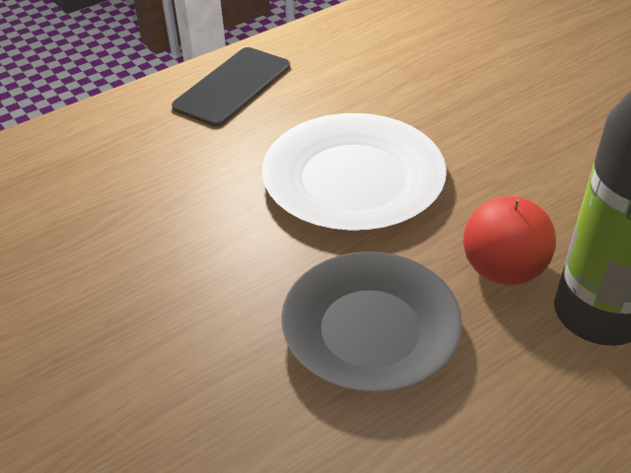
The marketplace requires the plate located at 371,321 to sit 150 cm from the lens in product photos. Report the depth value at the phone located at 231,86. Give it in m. 0.894
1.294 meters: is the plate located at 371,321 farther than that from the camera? Nope
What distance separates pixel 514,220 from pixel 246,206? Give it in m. 0.26
